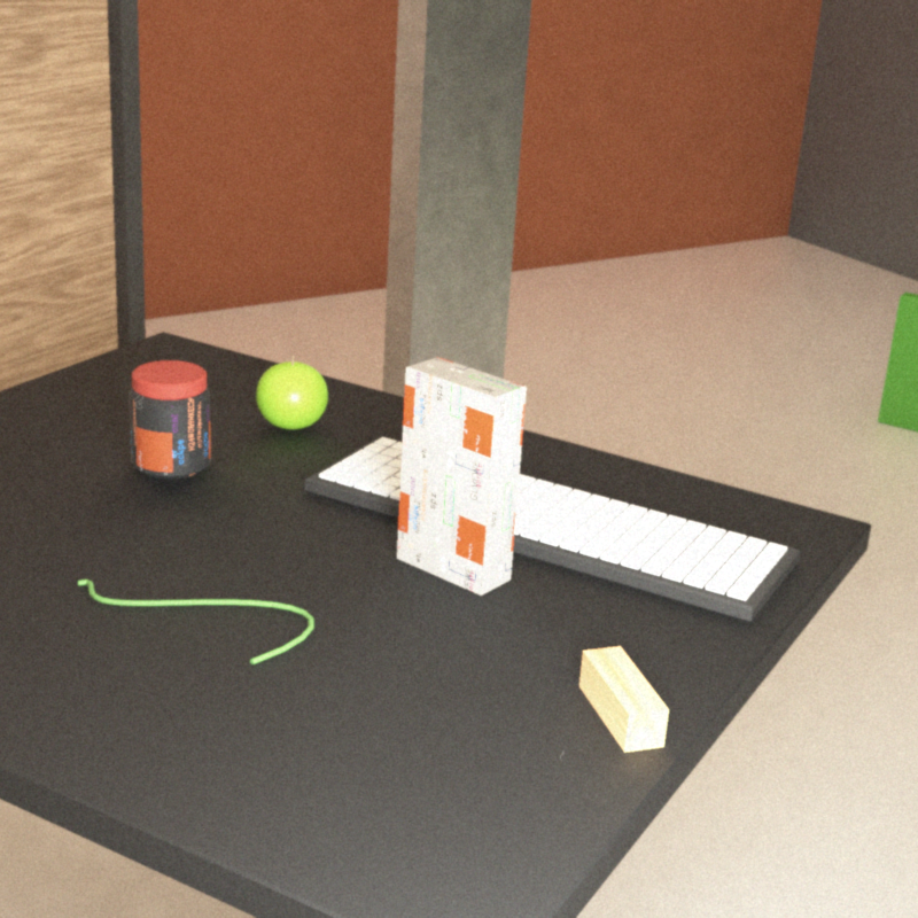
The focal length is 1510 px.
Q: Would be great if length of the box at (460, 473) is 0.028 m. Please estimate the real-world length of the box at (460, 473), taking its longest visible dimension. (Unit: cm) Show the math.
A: Depth ≈ 122.9 cm
Endpoints: (449, 581), (467, 368)
Apparent size = √((467 − 449)² + (581 − 368)²) = 214 px
Actual size = depth × apparent size / focal length = 122.9 × 214 / 1510 = 17.4 cm
